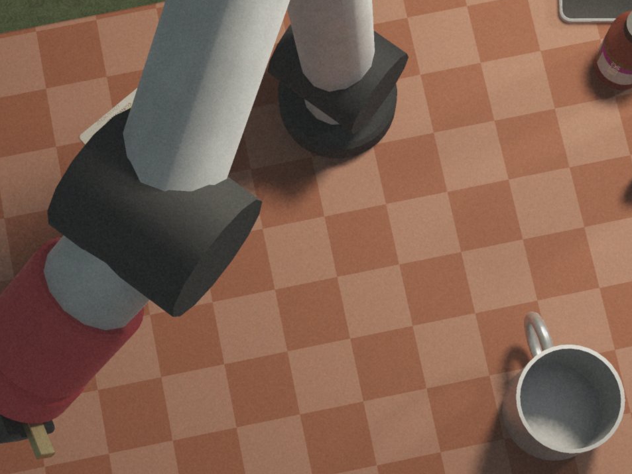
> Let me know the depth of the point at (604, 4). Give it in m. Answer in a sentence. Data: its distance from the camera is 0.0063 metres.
That 0.0063 metres doesn't fit this picture. I'd estimate 1.302 metres.
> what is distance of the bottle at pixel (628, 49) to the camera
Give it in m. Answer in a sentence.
I'd say 1.215 metres.
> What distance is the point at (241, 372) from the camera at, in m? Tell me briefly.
About 1.243 metres from the camera.
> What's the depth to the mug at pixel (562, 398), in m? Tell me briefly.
1.232 metres, roughly.
